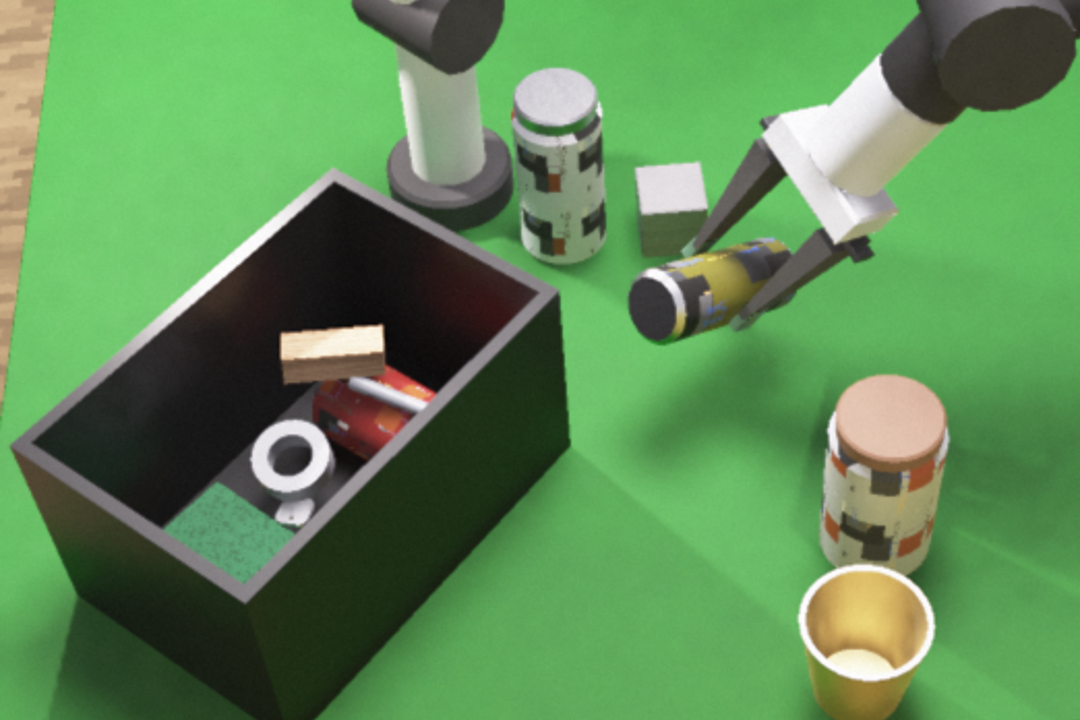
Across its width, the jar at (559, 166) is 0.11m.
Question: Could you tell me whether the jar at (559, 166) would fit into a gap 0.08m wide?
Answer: nope

